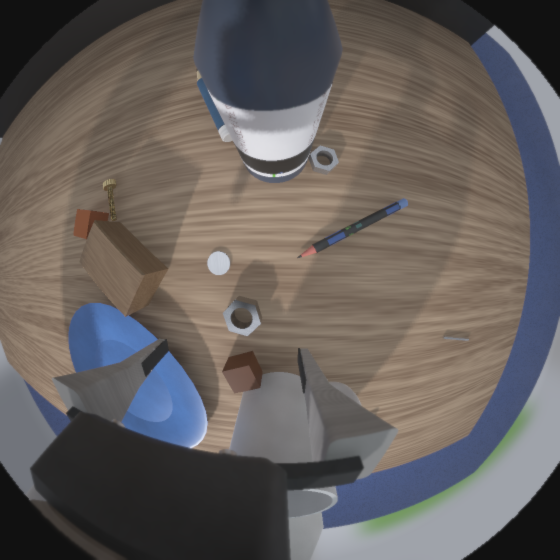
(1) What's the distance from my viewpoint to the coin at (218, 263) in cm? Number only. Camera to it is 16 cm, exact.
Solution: 16
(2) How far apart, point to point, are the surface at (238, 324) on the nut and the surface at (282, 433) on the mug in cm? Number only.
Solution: 9
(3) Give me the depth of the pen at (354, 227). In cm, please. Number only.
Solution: 14.9
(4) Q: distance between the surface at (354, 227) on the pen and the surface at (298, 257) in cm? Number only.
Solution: 5
